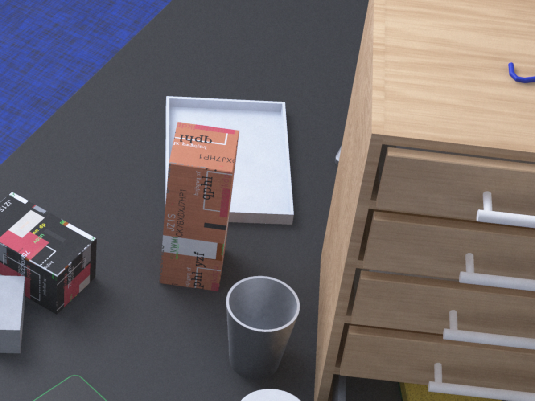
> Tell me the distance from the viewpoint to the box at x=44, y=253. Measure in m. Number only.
1.76
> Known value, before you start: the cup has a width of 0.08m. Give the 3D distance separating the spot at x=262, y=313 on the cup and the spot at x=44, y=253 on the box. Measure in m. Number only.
0.29
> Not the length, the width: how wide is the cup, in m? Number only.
0.08
